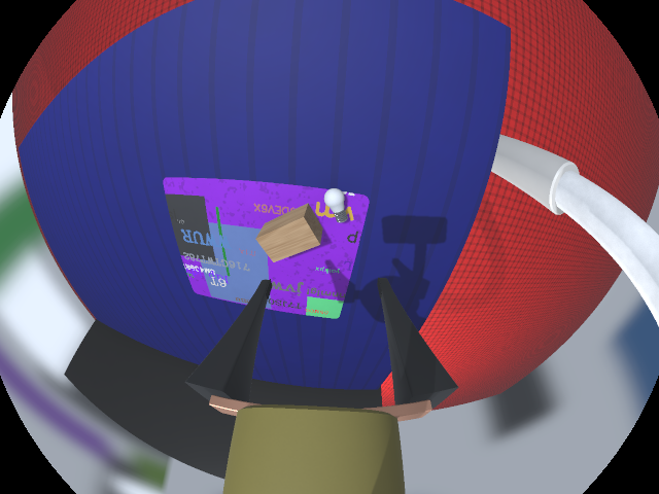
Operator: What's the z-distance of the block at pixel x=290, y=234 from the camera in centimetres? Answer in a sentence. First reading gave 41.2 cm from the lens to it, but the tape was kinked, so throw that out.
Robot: I'd say 23.9 cm.
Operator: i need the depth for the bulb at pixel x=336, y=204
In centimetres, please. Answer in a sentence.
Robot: The bulb at pixel x=336, y=204 sits about 23.2 cm away.
